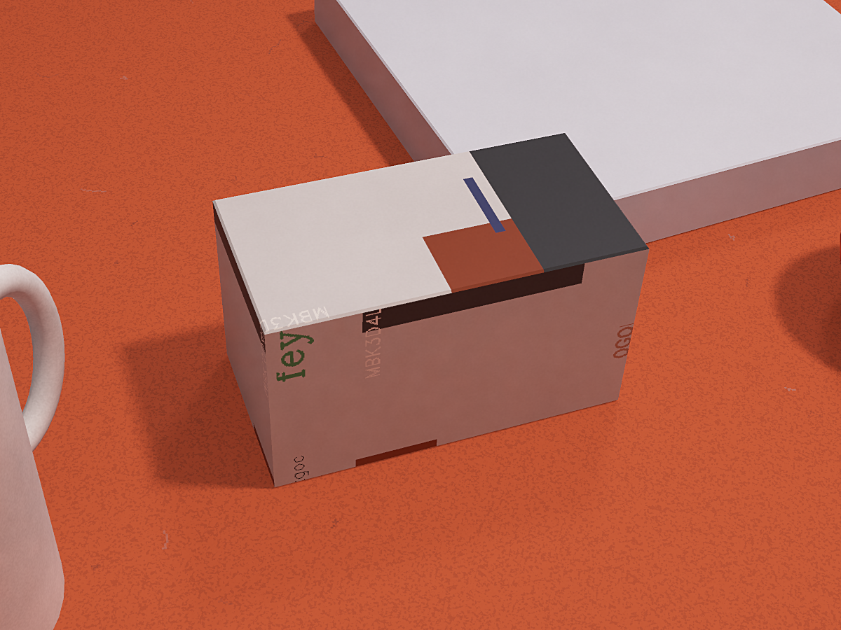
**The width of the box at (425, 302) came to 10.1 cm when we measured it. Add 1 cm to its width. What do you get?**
11.1 cm.

